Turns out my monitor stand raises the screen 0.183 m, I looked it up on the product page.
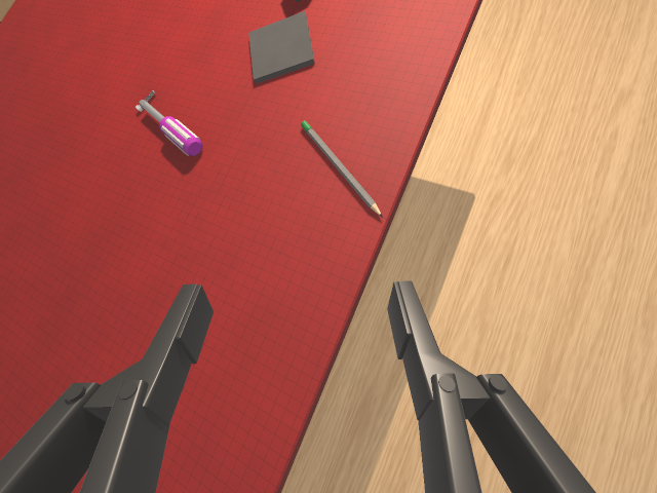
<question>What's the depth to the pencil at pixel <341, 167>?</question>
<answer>~0.284 m</answer>
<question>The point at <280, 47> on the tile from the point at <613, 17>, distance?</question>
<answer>~1.427 m</answer>
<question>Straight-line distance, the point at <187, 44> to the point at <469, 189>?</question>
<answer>~0.938 m</answer>
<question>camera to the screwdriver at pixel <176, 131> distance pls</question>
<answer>~0.326 m</answer>
